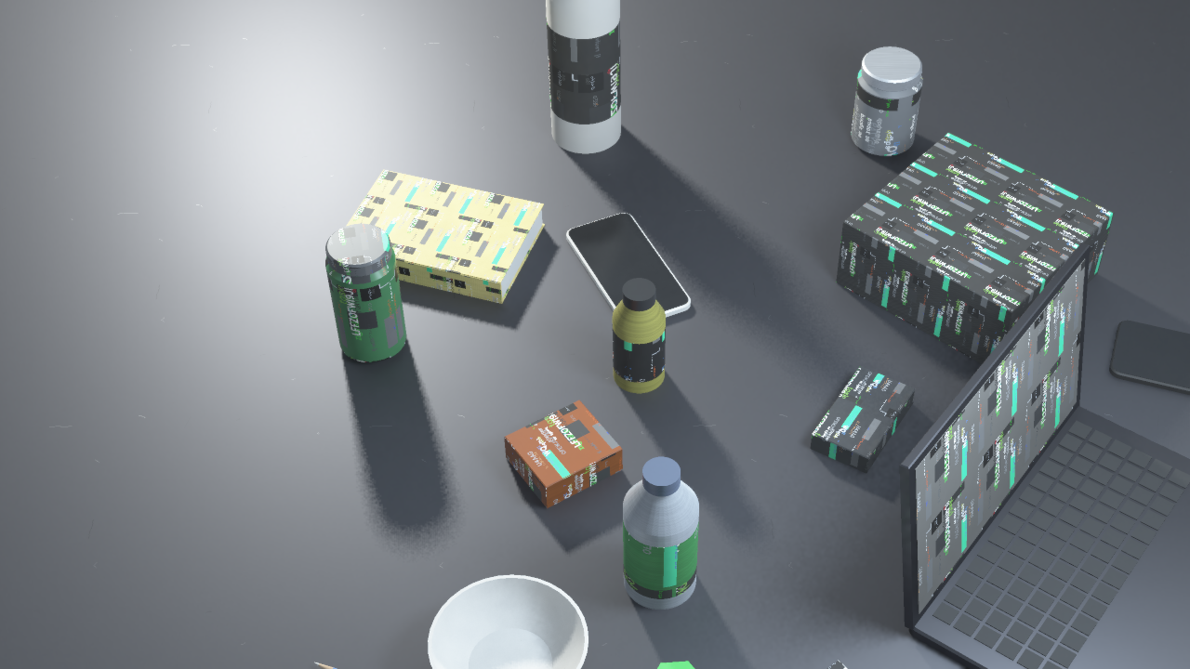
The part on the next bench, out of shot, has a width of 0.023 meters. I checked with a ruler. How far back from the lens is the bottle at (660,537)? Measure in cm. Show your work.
Physical size ~ 5.9 cm
Edge pixels: (623, 533), (697, 533)
Size in pixels = 697 - 623 = 74 px
Focal length ~ 1670 px
Distance = focal length * physical size / size in pixels = 1670 * 5.9 / 74 = 133.1 cm
